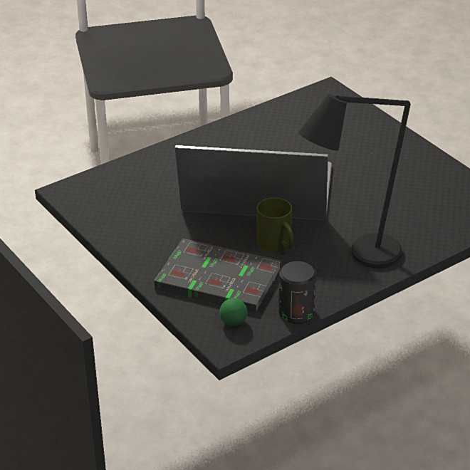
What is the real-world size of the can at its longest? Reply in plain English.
The true length of the can, not its pixel size, is 0.13m.

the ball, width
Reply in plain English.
The ball measures 0.05m across.

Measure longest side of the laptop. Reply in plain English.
The overall length of the laptop works out to 0.33m.

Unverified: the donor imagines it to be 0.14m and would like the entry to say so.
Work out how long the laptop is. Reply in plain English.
The true length of the laptop, not its pixel size, is 0.33m.

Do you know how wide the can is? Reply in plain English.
The width across the can works out to 0.07m.

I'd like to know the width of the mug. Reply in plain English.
In reality, the mug is 0.08m wide.

